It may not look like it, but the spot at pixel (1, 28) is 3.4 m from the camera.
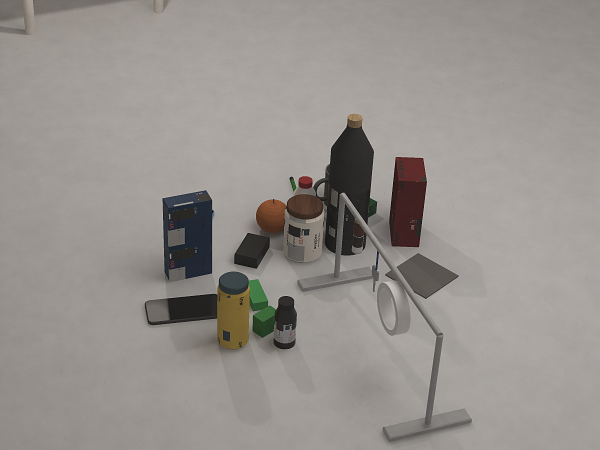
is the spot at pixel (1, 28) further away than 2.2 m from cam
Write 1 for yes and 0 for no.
1
